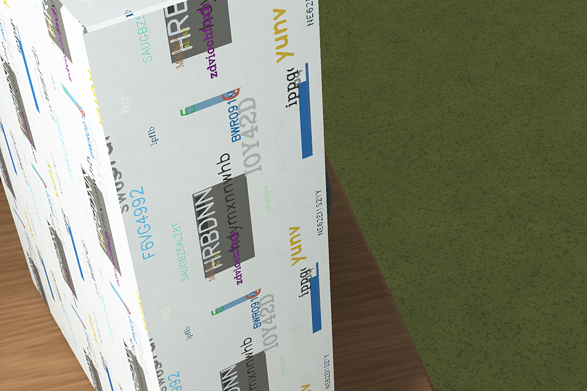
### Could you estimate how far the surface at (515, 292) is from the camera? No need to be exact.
66 inches

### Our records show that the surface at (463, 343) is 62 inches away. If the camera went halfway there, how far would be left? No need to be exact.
31 inches

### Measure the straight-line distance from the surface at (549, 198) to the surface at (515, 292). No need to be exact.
10 inches

